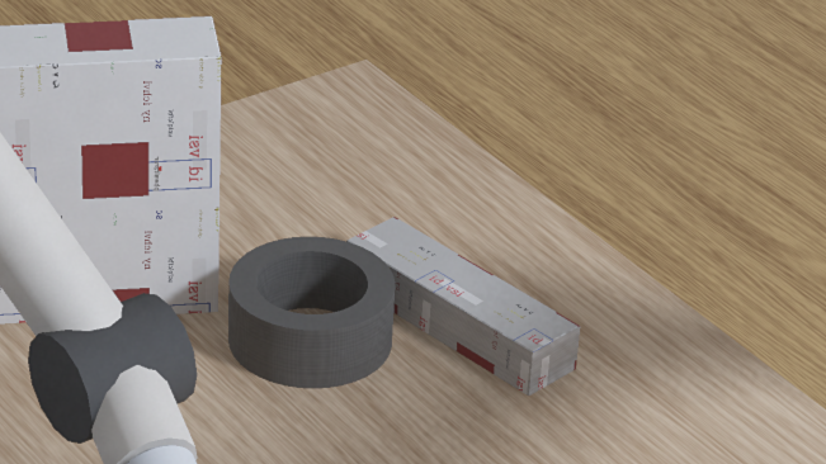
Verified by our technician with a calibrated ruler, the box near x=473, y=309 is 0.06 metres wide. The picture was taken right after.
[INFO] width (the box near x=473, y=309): 0.06 metres
